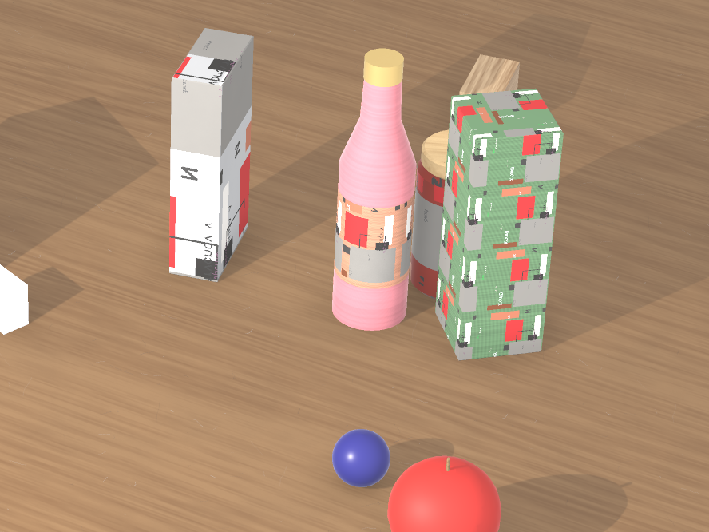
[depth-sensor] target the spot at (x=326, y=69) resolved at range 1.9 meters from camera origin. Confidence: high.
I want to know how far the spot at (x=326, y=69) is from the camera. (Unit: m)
1.9 meters.
